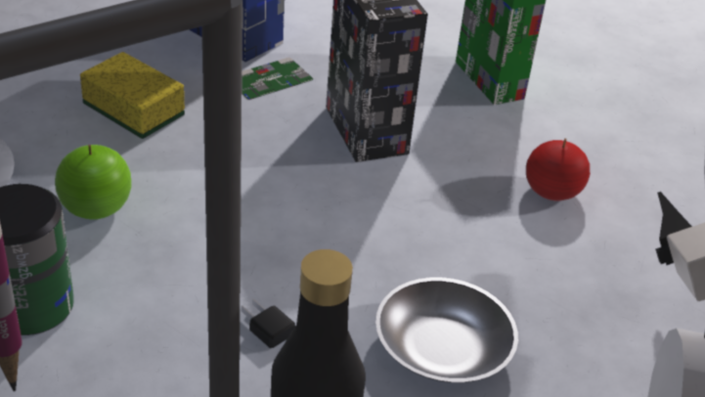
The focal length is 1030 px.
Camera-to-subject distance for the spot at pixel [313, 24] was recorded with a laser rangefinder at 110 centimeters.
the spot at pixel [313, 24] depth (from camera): 110 centimeters.
